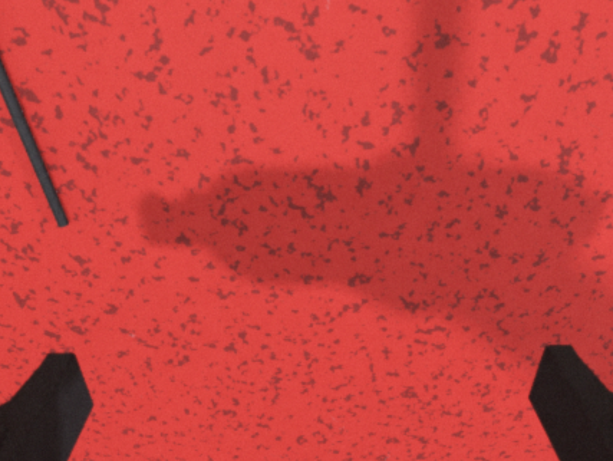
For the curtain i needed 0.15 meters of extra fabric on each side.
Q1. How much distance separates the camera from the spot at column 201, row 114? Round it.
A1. 0.17 meters

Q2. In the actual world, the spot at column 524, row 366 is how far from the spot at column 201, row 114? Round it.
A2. 0.2 meters

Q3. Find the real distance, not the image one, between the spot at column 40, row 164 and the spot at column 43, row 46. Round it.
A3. 0.04 meters

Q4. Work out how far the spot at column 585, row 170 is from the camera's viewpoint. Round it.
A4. 0.18 meters

